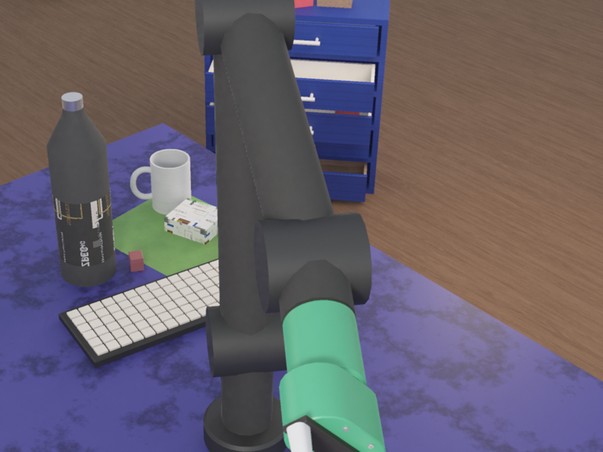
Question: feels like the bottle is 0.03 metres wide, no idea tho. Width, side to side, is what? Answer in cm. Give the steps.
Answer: Depth ≈ 156.3 cm
Endpoints: (52, 191), (109, 187)
Span in pixels = √((109 − 52)² + (191 − 187)²) = 57 px
Focal length ≈ 1040 px
Actual span = depth × span in pixels / focal length = 156.3 × 57 / 1040 = 8.6 cm
